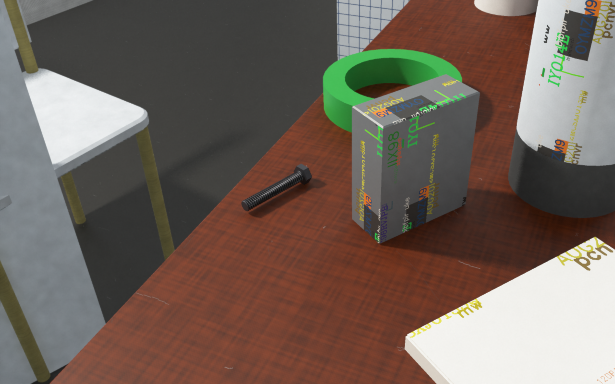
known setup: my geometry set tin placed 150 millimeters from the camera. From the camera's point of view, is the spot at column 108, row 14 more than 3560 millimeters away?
No.
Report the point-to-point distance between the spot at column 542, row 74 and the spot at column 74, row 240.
About 1084 millimeters.
